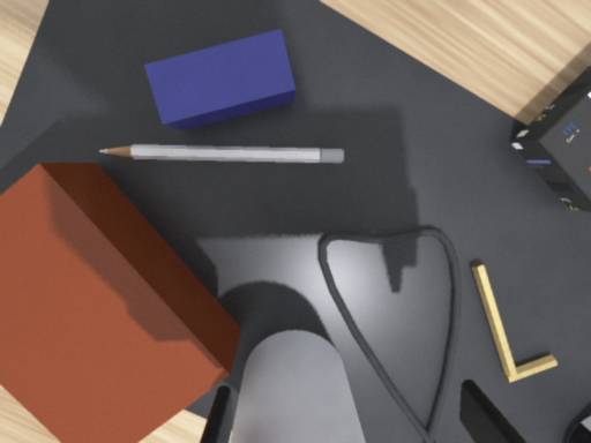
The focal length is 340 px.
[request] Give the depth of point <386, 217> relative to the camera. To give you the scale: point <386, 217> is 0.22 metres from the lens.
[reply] Depth: 0.22 metres.
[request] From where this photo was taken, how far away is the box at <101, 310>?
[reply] 0.172 metres from the camera.
